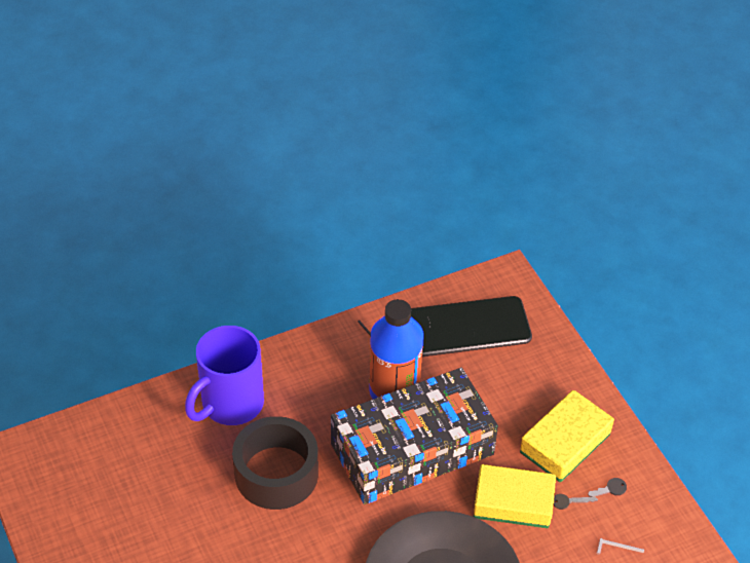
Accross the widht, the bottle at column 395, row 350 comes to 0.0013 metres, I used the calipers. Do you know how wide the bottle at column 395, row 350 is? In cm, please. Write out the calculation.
0.0013 metres can't be right, so I'll go by the picture.
Depth ≈ 174.8 cm
Endpoints: (370, 349), (421, 349)
Size in the image = 421 − 370 = 51 px
Focal length ≈ 1510 px
True size = depth × size in the image ÷ focal length = 174.8 × 51 ÷ 1510 = 5.9 cm
